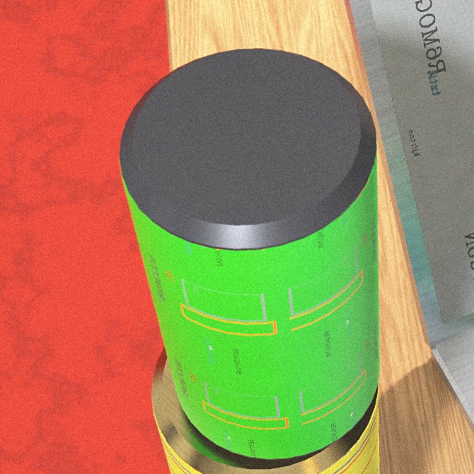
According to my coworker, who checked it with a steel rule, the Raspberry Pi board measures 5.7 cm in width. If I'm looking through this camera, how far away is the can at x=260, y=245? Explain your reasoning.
True size ≈ 6.3 cm
Endpoints: (142, 256), (378, 251)
Size in pixels = √((378 − 142)² + (256 − 251)²) = 236 px
Focal length ≈ 1420 px
Distance = focal length × true size ÷ size in pixels = 1420 × 6.3 ÷ 236 = 37.9 cm
